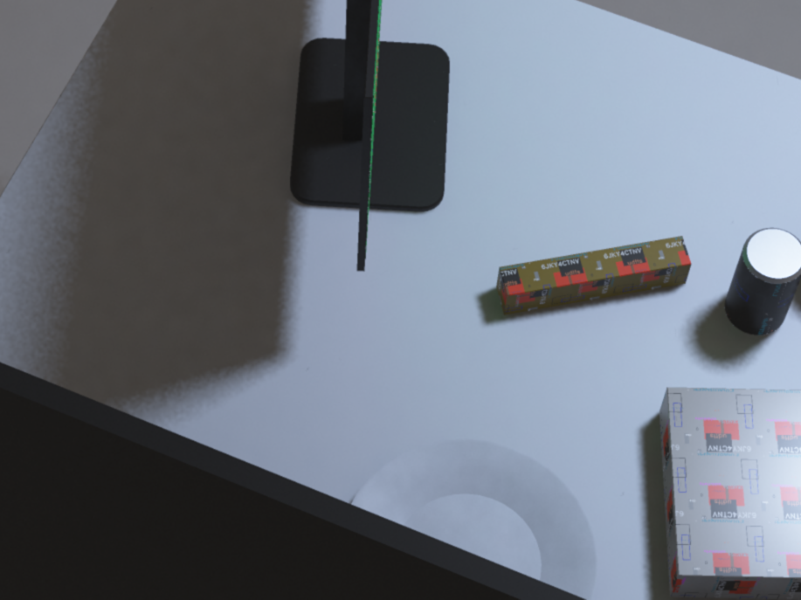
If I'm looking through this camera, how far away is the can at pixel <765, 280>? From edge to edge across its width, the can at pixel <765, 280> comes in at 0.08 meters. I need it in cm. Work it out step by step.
Real span = 8.0 cm, as given
Endpoints: (734, 271), (795, 291)
Span in the image = √((795 − 734)² + (291 − 271)²) = 64 px
Focal length ≈ 2260 px
Depth = focal length × real span / span in the image = 2260 × 8.0 / 64 = 282.5 cm
